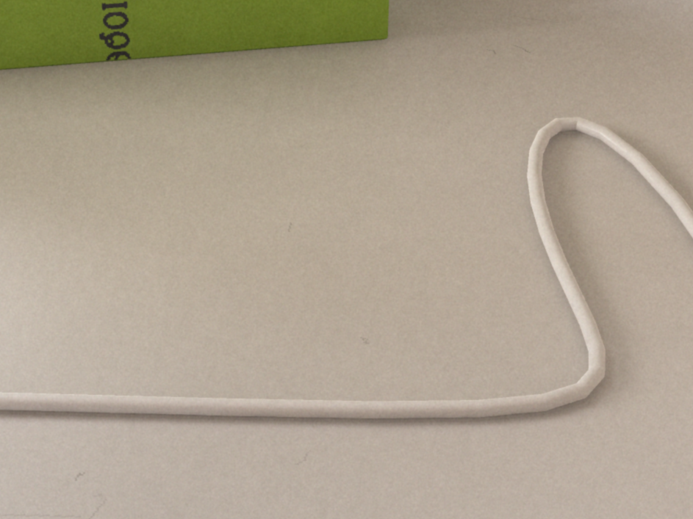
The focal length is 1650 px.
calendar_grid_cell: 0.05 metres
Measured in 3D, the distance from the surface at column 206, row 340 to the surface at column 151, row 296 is 0.019 metres.
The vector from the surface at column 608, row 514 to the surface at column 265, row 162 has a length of 0.131 metres.
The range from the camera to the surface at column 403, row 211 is 0.37 metres.
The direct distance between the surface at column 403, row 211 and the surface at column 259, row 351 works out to 0.058 metres.
